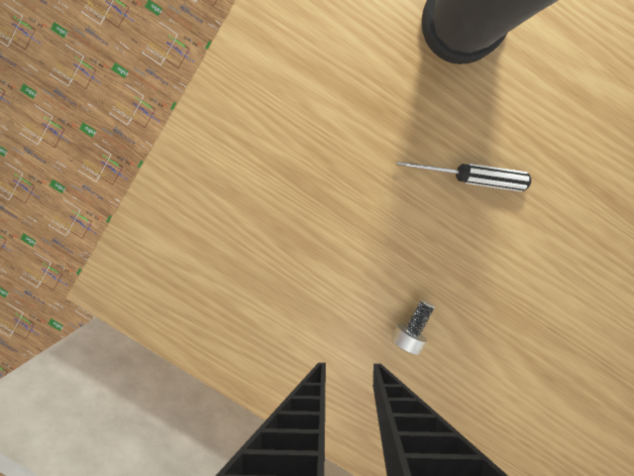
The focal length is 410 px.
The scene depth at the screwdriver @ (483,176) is 448 millimetres.
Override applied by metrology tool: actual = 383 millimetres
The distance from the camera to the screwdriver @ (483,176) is 383 millimetres.
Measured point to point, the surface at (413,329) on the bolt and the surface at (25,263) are 1143 millimetres apart.
